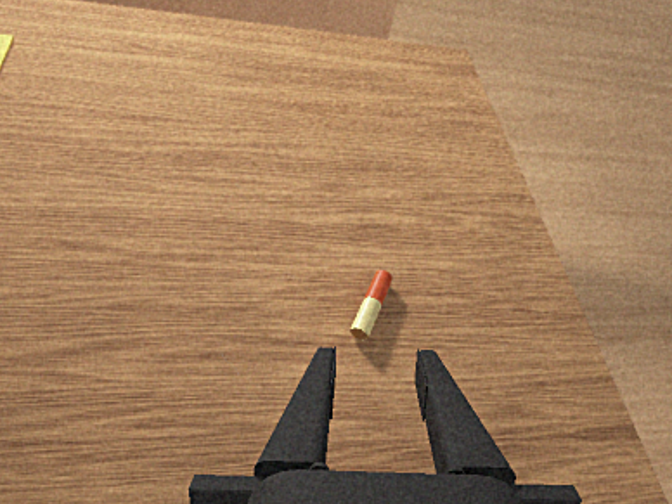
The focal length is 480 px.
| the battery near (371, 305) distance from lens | 26.2 cm |
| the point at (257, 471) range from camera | 12.5 cm |
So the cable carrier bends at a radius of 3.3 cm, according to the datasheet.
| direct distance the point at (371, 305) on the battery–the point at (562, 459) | 12.4 cm |
